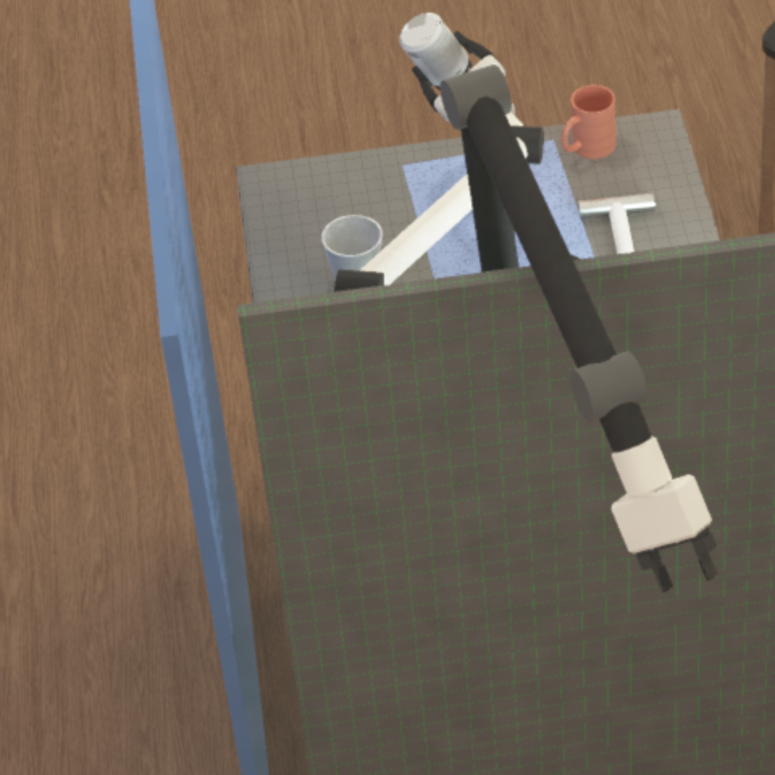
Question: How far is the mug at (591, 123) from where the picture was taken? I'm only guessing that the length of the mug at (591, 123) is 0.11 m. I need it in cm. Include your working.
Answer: True span ≈ 10.7 cm
Endpoints: (587, 86), (587, 157)
Span in the image = 157 − 86 = 71 px
Focal length ≈ 2690 px
Distance from the camera = focal length × true span ÷ span in the image = 2690 × 10.7 ÷ 71 = 405.4 cm
